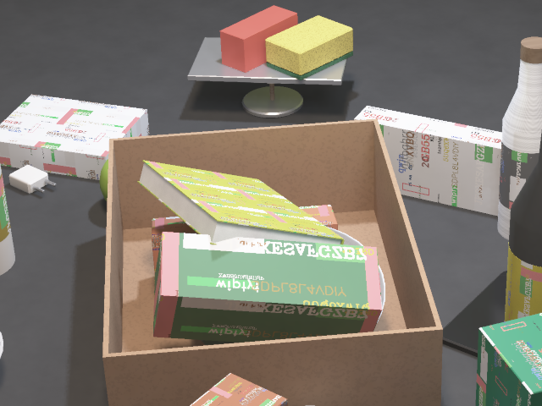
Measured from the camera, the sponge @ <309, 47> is 1.8 m away.
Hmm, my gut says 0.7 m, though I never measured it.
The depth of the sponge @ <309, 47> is 1.8 m.
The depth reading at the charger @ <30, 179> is 1.7 m.
